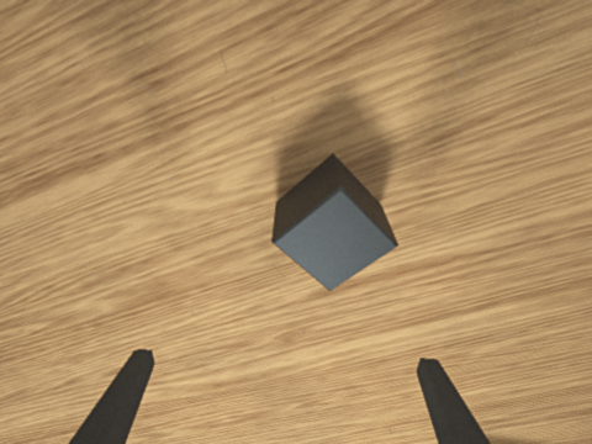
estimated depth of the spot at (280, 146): 14.9 centimeters
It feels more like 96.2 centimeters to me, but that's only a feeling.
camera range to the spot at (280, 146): 14.9 centimeters
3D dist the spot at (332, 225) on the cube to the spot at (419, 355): 13.7 centimeters
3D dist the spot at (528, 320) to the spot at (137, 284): 22 centimeters
